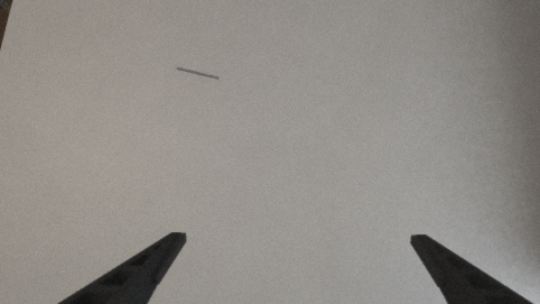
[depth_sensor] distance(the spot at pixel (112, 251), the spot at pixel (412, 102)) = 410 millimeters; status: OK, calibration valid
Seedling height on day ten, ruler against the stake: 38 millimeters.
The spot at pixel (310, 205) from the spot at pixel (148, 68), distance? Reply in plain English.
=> It comes to 261 millimeters.
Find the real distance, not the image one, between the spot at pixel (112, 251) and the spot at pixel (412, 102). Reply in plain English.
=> Based on your figure, 410 millimeters.
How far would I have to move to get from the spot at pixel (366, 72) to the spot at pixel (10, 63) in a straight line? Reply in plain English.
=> I get 435 millimeters.
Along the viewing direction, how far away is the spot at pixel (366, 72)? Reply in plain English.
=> That's 429 millimeters.
